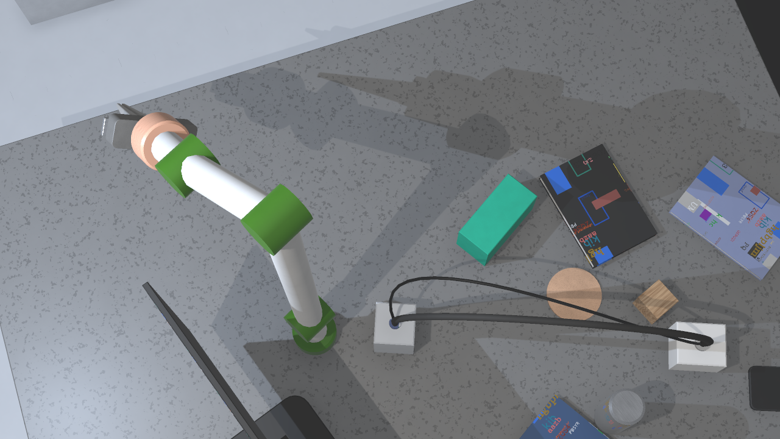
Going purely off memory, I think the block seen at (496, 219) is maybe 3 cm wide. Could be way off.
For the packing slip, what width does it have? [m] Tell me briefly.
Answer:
About 0.06 meters.
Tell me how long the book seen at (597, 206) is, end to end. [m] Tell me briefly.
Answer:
Roughly 0.17 meters at its longest.
